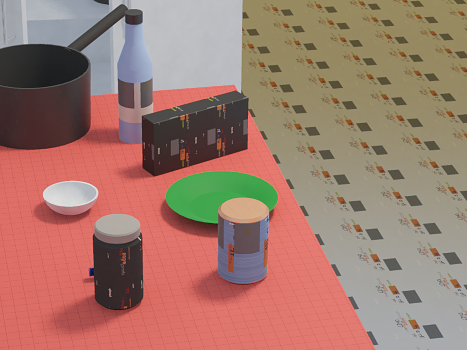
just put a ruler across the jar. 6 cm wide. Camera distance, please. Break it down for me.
Real span ≈ 6.0 cm (as stated)
Endpoints: (93, 262), (142, 261)
Span in pixels = √((142 − 93)² + (262 − 261)²) = 49 px
Focal length ≈ 1560 px
Distance = focal length × real span / span in pixels = 1560 × 6.0 / 49 = 191.0 cm
